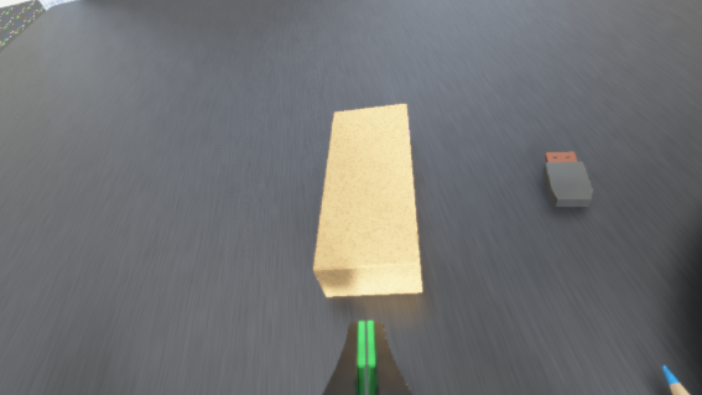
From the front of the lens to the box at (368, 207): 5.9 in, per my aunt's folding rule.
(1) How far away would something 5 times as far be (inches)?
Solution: 29.5 in
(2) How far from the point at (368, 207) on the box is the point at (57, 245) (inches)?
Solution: ~6.9 in
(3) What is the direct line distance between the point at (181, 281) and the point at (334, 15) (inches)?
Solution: ~10.5 in
